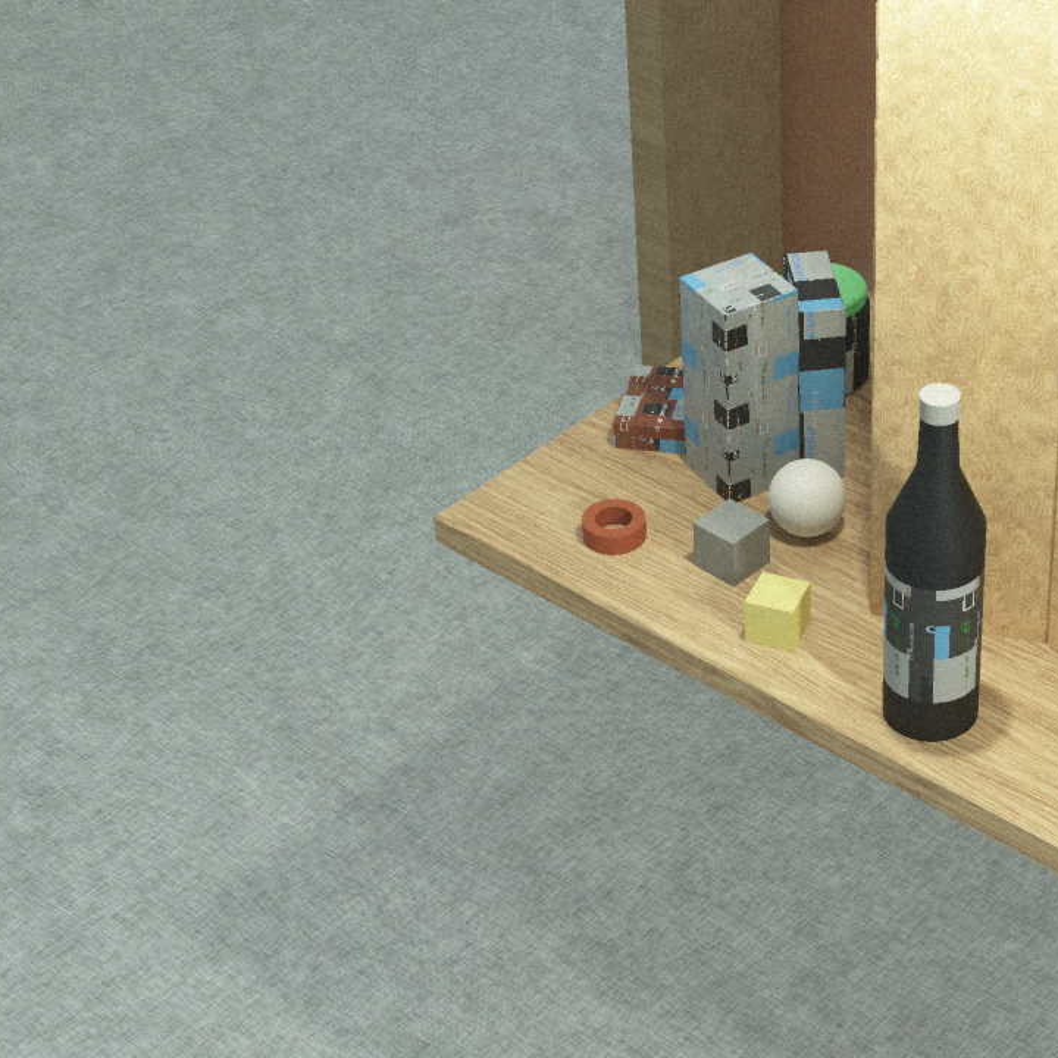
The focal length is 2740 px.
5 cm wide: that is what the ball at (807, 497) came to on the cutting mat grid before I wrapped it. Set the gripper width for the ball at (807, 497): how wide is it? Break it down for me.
Real size ≈ 5.0 cm (your figure)
There's nothing to calculate: the width is 5.0 cm.
